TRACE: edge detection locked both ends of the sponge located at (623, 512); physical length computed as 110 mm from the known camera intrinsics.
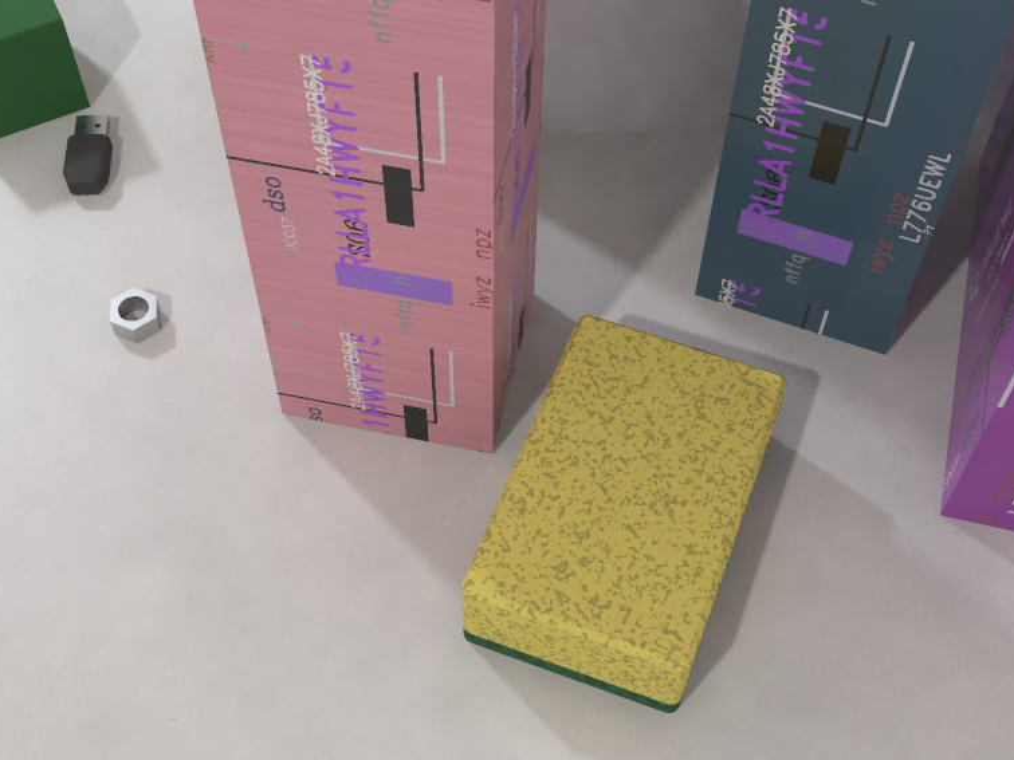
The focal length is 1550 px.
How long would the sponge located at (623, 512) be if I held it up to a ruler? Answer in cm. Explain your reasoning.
Real size = 11.0 cm (given)
So the length is 11.0 cm.
